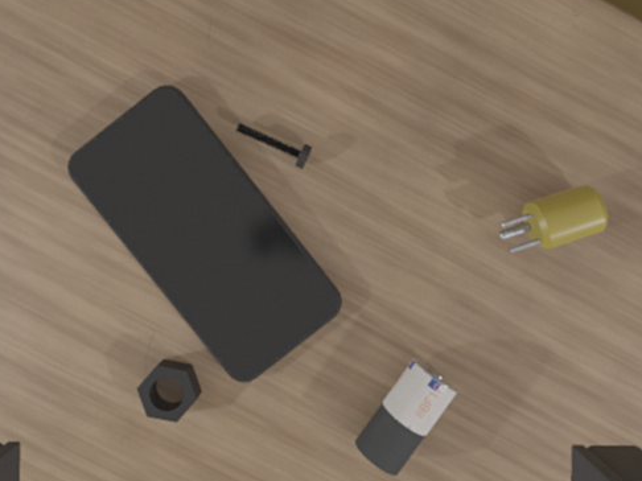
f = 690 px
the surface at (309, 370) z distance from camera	35 centimetres
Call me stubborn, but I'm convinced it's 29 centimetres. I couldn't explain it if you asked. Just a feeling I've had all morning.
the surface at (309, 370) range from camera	35 centimetres
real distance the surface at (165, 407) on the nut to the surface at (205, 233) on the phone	9 centimetres
